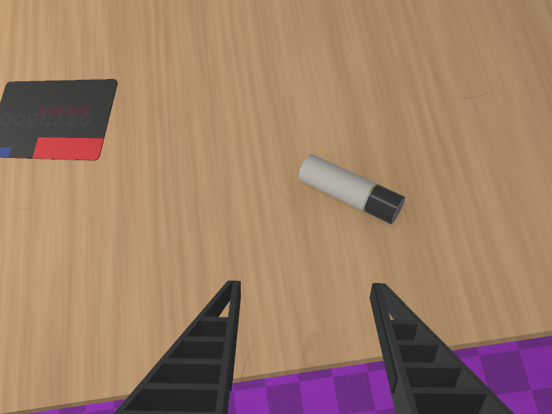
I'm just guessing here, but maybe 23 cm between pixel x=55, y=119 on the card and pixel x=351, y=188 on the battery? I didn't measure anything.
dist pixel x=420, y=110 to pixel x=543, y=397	66 cm
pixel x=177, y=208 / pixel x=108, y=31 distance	14 cm
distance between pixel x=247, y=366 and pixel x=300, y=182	9 cm
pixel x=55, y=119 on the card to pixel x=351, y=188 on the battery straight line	19 cm
